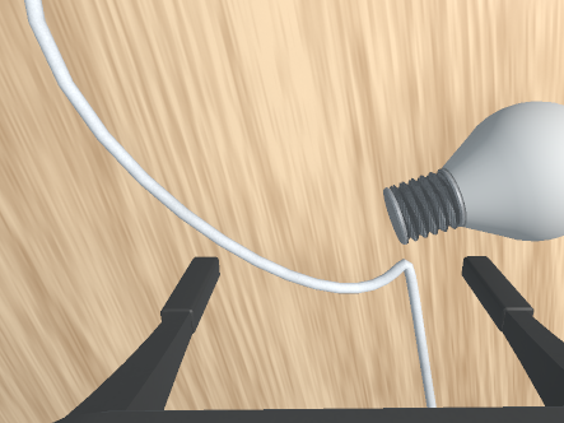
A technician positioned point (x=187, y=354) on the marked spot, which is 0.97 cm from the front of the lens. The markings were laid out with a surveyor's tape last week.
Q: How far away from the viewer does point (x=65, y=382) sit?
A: Approx. 23 cm
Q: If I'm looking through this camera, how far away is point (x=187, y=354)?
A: About 22 cm, going by the photo. Is 0.97 cm a typo?
